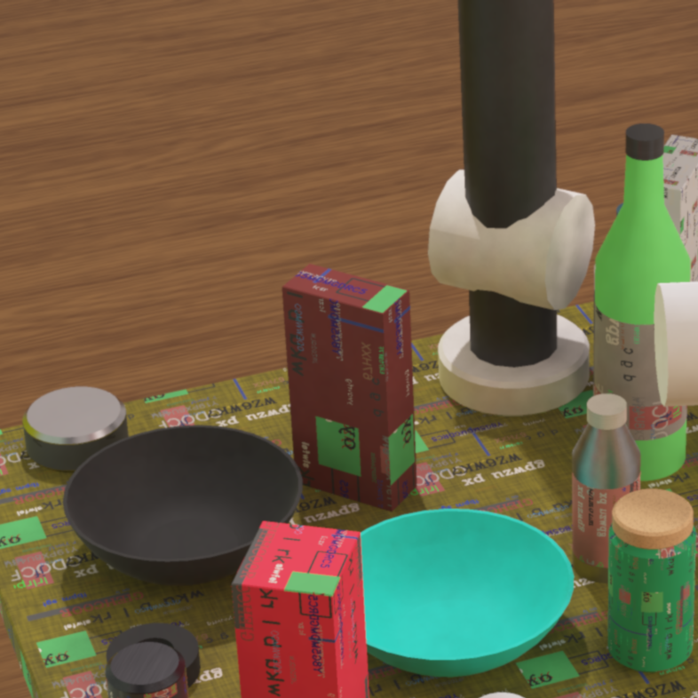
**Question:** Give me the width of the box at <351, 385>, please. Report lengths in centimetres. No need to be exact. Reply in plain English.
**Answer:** 10 cm or so.

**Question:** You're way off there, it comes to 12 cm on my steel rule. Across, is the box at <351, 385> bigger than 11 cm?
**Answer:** yes

